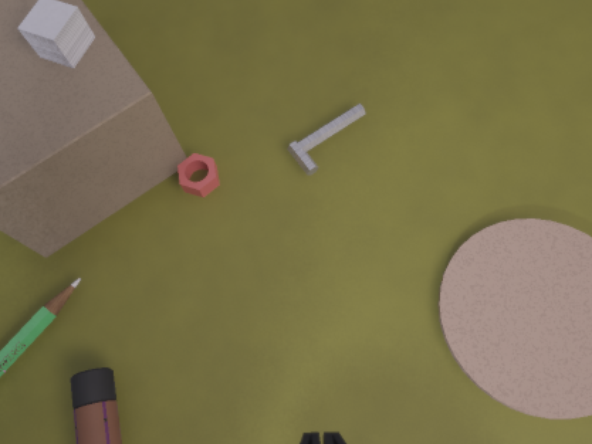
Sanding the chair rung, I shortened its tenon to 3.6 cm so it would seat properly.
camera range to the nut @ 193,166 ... 28.2 cm
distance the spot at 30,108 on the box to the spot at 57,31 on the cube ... 3.6 cm
